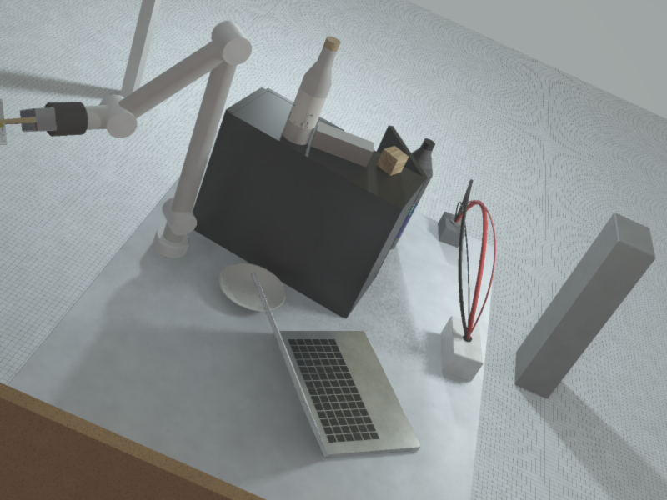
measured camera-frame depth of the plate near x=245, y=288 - 1.8 meters.
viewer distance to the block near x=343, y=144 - 1.73 meters.
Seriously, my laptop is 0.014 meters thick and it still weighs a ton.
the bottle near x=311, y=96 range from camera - 1.66 meters.
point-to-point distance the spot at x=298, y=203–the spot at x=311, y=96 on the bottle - 0.24 meters.
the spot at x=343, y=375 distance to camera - 1.69 meters.
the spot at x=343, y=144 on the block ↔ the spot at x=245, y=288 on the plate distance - 0.38 meters.
